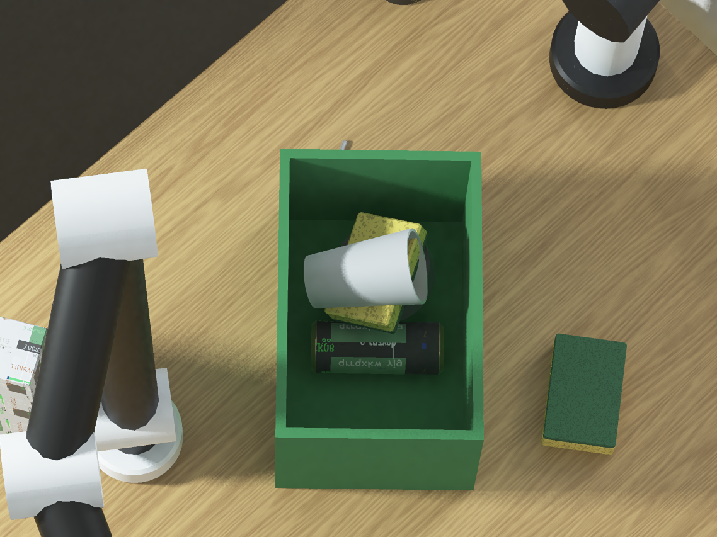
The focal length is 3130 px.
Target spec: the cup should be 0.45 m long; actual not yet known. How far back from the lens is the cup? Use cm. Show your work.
Real size ≈ 12.8 cm
Edge pixels: (305, 284), (426, 264)
Apparent size = sqrt((426 - 305)^2 + (284 - 264)^2) = 123 px
Distance from the camera = focal length * real size / apparent size = 3130 * 12.8 / 123 = 325.7 cm
